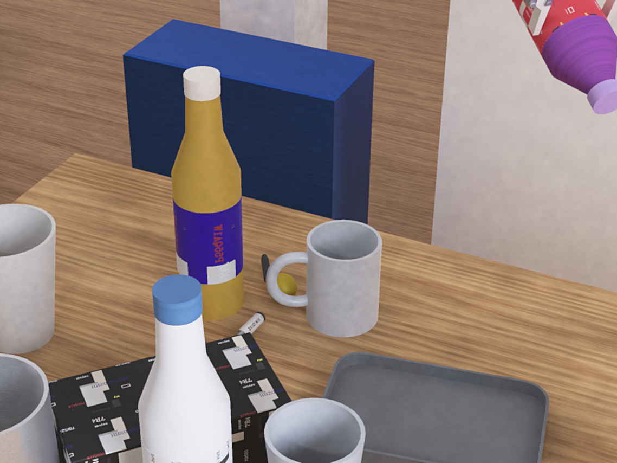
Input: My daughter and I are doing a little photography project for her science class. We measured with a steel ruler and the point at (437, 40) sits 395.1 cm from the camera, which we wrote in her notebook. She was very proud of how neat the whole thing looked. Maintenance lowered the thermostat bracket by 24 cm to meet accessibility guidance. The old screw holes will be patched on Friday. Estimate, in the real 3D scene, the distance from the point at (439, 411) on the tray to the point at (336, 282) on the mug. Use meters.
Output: 0.146
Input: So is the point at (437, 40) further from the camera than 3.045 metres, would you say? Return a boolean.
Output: True
